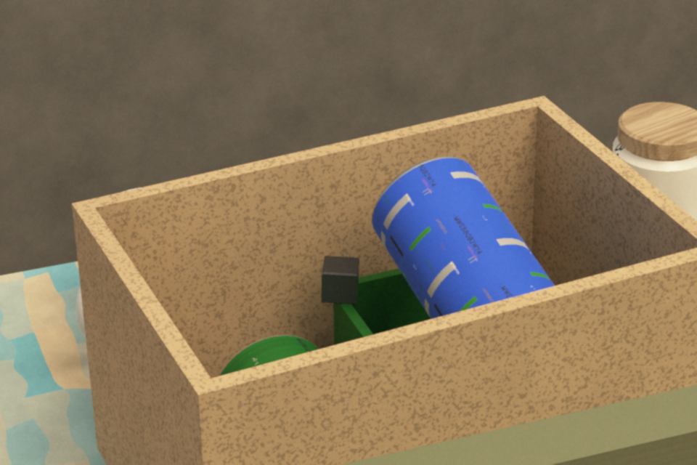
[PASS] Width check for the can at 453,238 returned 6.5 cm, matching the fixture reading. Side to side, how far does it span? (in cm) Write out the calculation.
True size ≈ 6.5 cm (given)
Answer: 6.5 cm
